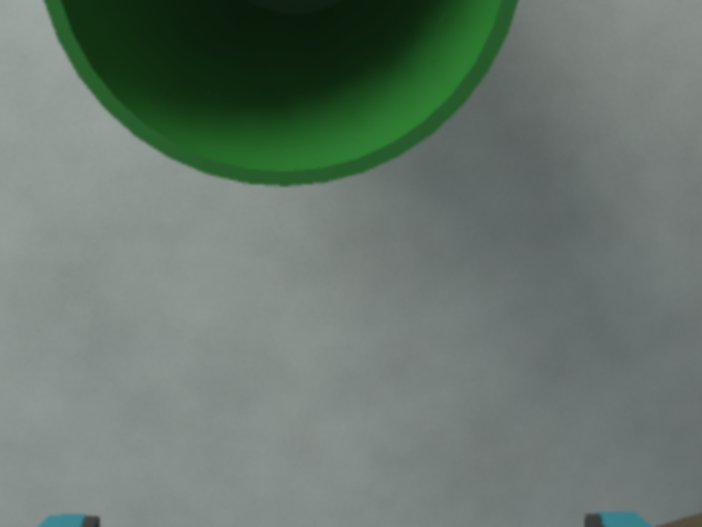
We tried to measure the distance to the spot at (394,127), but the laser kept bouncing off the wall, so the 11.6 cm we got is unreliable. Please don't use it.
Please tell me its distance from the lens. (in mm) Around 194 millimeters
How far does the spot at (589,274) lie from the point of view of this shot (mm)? Around 326 millimeters
